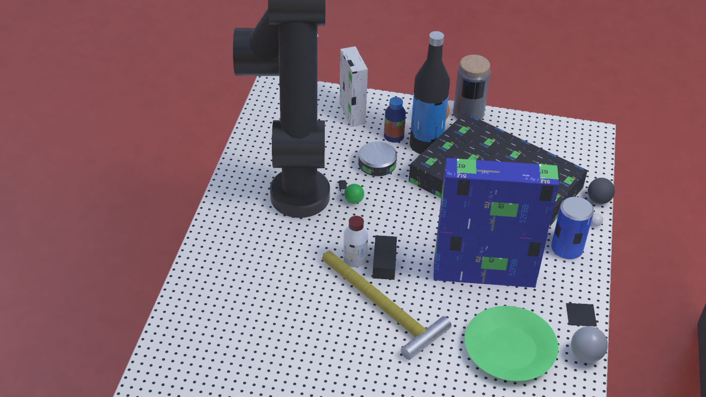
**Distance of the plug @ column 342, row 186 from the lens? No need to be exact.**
The camera sees the plug @ column 342, row 186 at a depth of 218 centimeters.

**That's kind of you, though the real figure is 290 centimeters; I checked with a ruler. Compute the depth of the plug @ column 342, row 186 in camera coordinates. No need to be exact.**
Along the camera's viewing axis, the plug @ column 342, row 186 is 290 centimeters out.

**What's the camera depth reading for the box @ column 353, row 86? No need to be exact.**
The box @ column 353, row 86 sits 300 centimeters from the camera.

